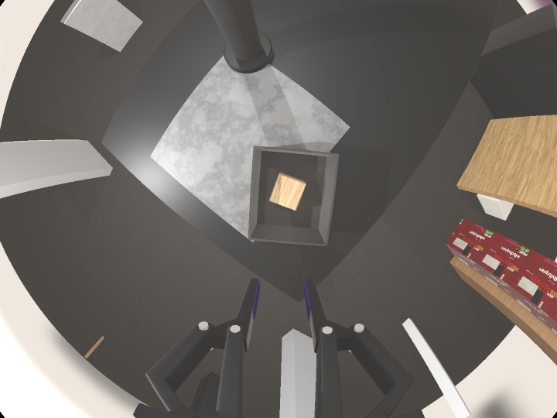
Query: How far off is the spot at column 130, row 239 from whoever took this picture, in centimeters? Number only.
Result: 135.4
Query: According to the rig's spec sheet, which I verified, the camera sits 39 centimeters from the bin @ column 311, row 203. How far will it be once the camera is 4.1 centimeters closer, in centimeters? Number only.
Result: 34.9
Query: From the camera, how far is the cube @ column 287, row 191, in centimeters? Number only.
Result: 33.9
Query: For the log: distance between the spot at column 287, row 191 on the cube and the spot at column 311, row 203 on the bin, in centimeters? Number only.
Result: 7.1
